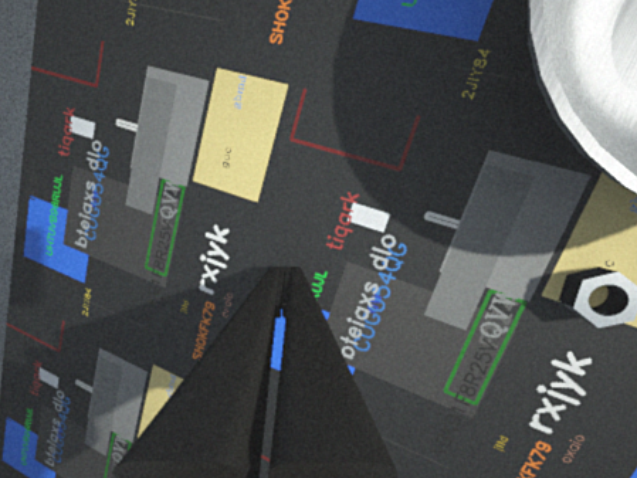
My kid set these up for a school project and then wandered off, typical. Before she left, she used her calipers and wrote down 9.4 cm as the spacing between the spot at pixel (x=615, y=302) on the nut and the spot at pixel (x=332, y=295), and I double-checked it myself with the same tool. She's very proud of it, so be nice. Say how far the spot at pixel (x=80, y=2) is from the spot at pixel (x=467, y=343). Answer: 22.7 cm
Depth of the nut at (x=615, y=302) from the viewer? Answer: 9.9 cm
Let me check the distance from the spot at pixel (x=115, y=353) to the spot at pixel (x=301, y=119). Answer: 15.4 cm
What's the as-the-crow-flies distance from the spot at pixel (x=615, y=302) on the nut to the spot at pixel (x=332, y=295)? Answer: 9.4 cm
